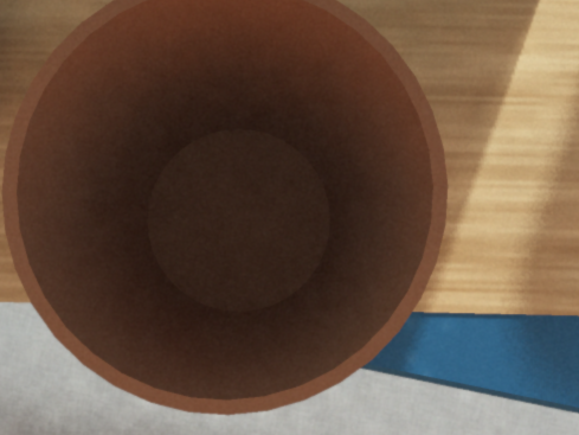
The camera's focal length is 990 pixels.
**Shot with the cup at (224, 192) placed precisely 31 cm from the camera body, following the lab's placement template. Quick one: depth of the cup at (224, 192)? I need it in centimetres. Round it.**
Seen from the camera, the cup at (224, 192) lies at a depth of 31 cm.

